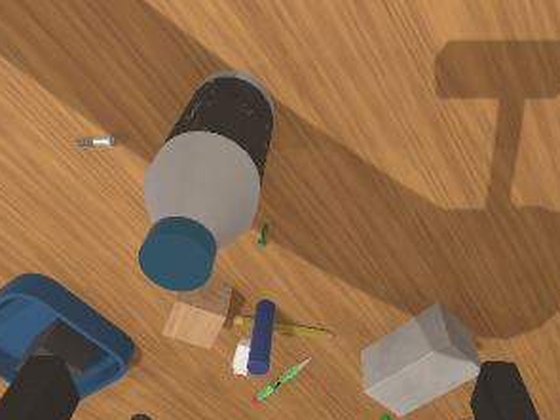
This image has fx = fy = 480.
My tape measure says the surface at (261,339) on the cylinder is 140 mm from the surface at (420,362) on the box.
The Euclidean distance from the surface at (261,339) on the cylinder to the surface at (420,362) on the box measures 140 mm.
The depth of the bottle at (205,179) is 226 mm.
